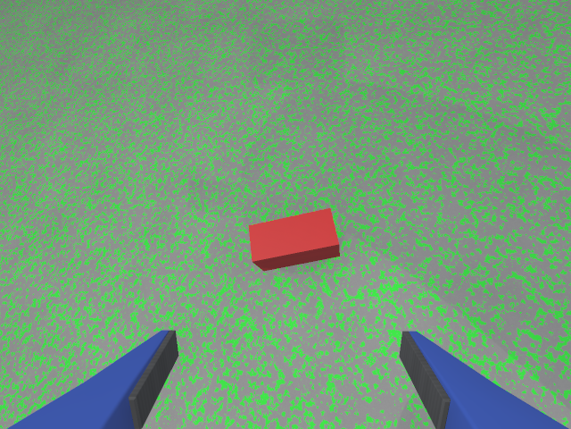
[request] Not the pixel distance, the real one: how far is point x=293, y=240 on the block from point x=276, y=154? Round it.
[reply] 0.1 meters
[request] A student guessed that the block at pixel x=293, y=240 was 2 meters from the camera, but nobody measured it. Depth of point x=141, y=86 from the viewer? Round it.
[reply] 0.32 meters
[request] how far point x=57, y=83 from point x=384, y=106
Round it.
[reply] 0.4 meters
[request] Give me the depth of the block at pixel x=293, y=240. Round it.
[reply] 0.18 meters
